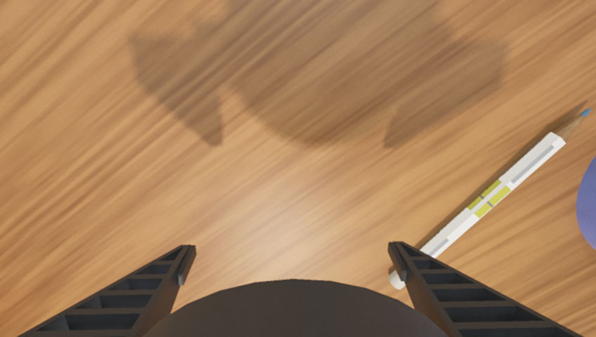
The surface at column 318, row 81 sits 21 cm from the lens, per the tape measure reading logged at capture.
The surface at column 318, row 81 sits 21 cm from the camera.
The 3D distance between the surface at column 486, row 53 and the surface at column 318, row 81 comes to 10 cm.
